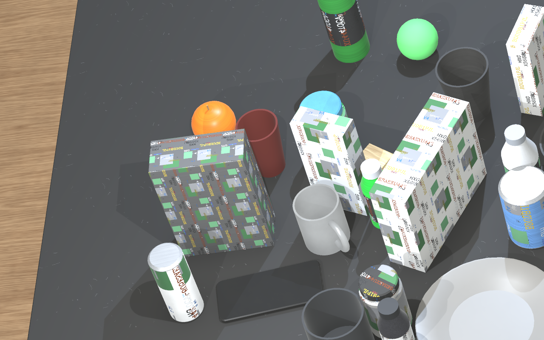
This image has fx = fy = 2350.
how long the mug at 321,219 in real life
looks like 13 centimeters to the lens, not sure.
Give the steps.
Depth: about 352.0 cm
Edges: (310, 185), (332, 253)
Apparent size = sqrt((332 - 310)^2 + (253 - 185)^2) = 71 px
Real size = depth * apparent size / focal length = 352.0 * 71 / 2350 = 10.6 cm
